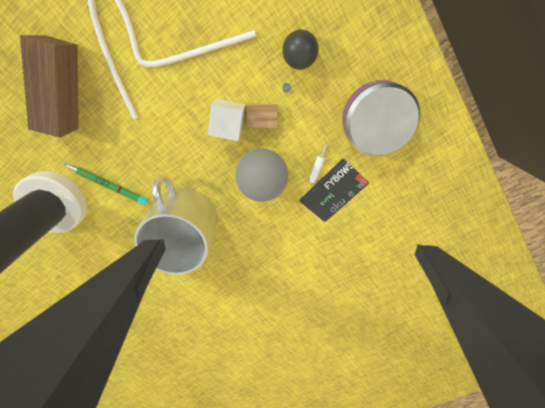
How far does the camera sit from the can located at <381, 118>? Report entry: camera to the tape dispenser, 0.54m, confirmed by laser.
Roughly 0.365m.
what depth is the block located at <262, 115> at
Roughly 0.387m.
